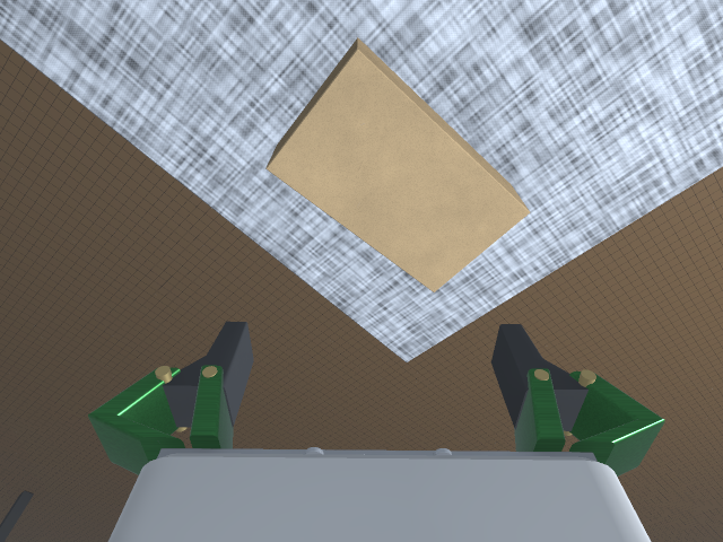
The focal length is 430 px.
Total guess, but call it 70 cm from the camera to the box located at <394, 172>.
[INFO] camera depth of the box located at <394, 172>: 37.2 cm.
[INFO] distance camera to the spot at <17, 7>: 35.8 cm.
